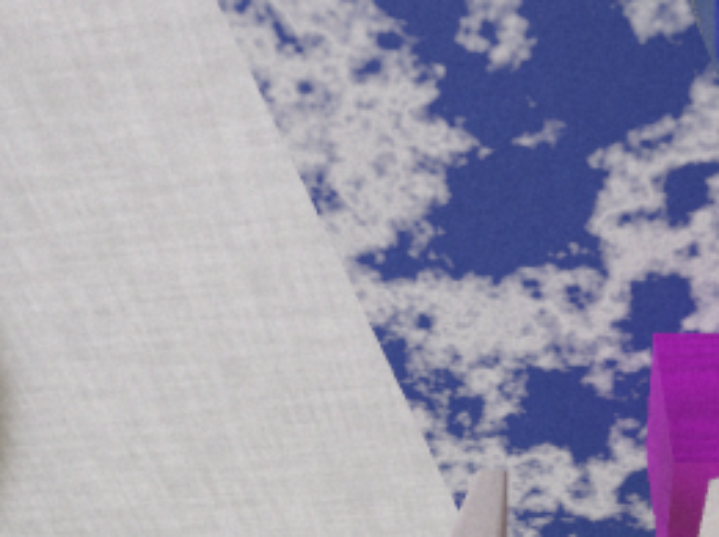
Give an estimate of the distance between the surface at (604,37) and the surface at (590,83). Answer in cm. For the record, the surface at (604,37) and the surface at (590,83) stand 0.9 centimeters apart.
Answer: 0.9 centimeters
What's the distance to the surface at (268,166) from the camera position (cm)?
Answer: 18.6 centimeters
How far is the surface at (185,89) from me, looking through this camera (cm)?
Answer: 17.9 centimeters
